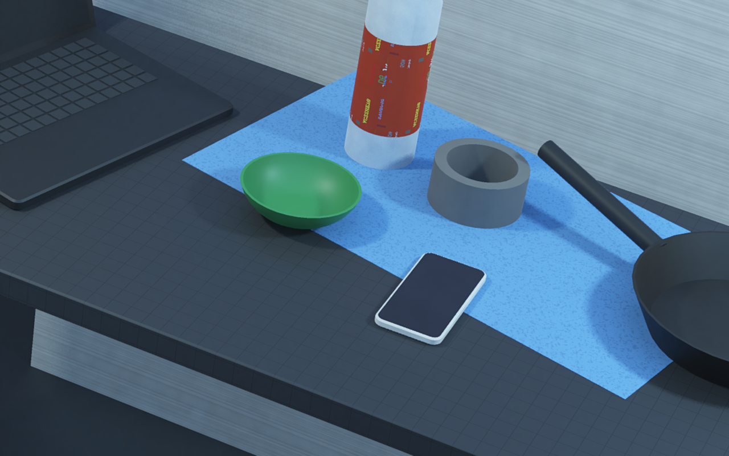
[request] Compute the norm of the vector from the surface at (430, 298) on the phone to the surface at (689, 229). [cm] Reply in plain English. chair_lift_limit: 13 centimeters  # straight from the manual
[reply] Estimated: 35 centimeters.
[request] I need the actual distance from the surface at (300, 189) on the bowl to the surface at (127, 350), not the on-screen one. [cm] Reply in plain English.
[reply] About 104 centimeters apart.
